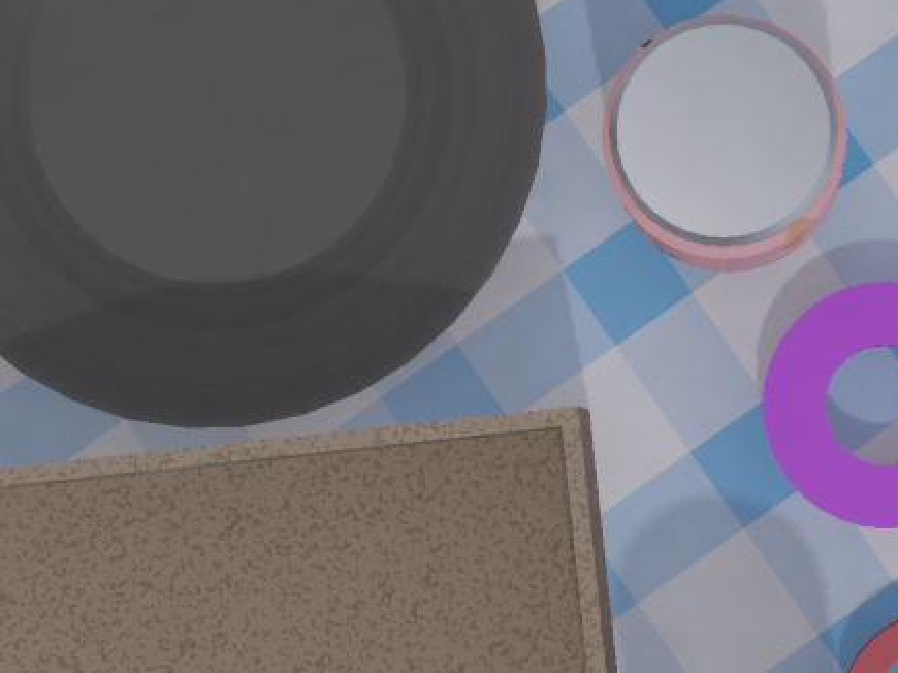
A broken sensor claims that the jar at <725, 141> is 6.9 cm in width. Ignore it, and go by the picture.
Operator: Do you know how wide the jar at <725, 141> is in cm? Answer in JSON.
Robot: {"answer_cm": 6}
